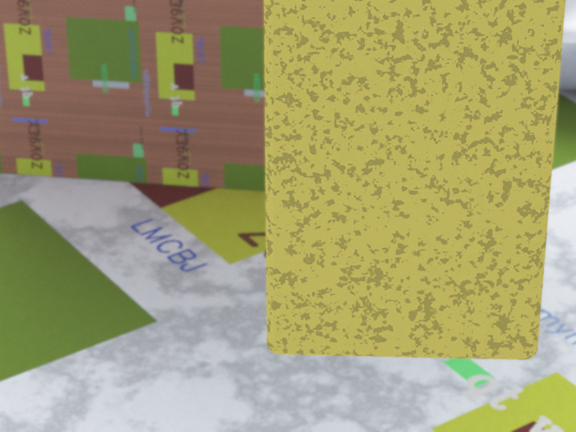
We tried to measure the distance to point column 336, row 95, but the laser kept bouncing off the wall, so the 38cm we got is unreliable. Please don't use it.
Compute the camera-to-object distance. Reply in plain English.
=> Estimated at 46.4cm.
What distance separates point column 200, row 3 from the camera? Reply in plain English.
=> Somewhere near 93.7cm.
